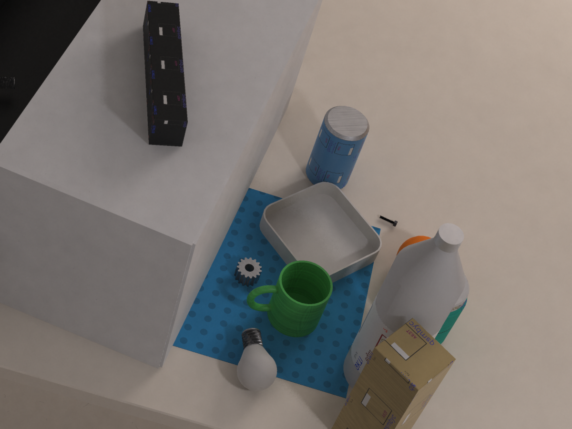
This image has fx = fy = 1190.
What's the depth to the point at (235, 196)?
1.57 m
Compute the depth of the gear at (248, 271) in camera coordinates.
1.61 m
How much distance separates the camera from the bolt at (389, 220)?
1.75 m
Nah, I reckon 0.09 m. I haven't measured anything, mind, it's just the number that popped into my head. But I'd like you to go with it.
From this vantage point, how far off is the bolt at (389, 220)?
1.75 m
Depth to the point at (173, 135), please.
1.38 m
